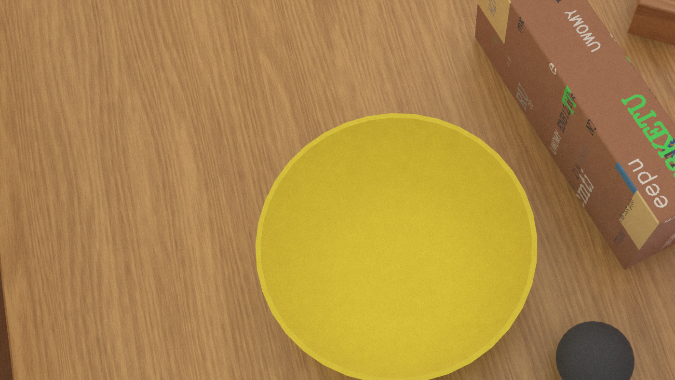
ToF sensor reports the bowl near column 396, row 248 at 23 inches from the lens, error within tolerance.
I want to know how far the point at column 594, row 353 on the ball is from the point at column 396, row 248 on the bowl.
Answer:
5.6 inches.
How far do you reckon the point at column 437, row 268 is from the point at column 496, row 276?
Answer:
1.6 inches.
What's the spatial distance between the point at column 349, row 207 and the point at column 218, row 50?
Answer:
6.2 inches.
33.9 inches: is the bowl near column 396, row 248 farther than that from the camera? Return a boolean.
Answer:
False
